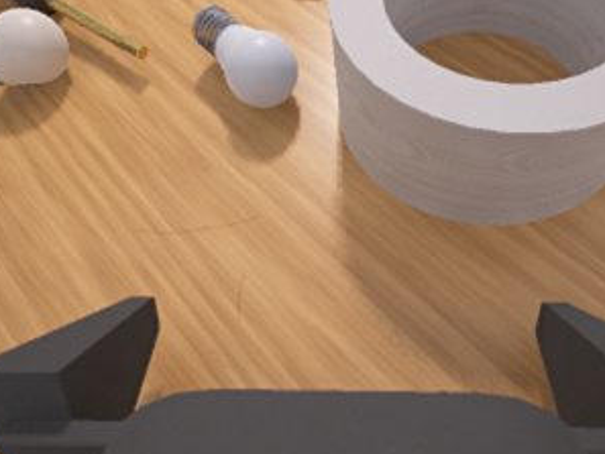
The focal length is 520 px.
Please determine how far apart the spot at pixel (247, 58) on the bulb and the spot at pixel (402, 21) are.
about 6 centimetres
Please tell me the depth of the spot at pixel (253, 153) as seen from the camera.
about 19.5 centimetres
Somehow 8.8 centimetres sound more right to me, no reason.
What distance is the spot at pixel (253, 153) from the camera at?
about 19.5 centimetres
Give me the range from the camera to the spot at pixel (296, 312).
about 16.3 centimetres
